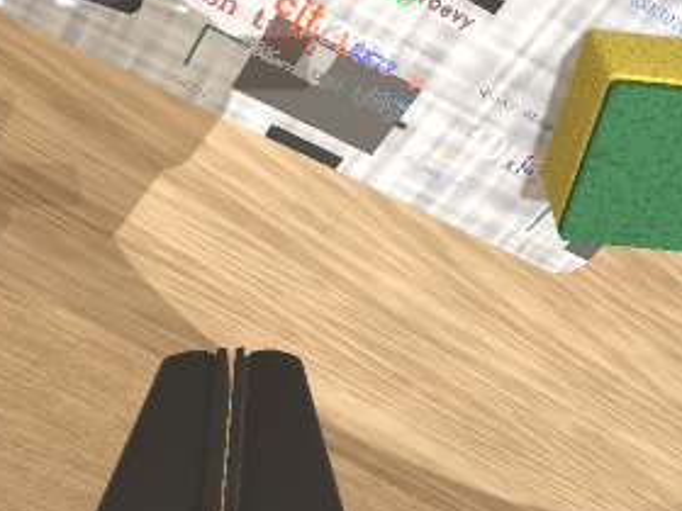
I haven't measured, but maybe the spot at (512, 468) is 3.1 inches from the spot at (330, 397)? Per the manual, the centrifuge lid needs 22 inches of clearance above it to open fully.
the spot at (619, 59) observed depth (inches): 11.7
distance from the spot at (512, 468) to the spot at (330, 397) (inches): 4.5
